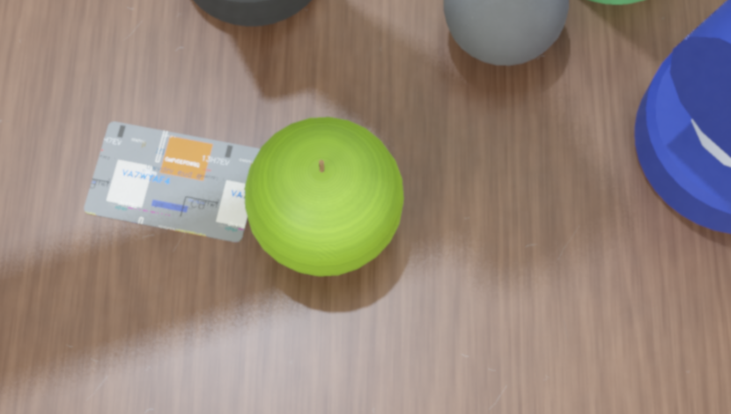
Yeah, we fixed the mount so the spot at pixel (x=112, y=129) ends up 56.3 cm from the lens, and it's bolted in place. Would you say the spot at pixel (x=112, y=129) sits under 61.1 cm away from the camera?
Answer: yes
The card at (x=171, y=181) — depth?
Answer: 55.4 cm
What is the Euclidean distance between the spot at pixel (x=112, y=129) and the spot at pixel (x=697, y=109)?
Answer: 27.4 cm
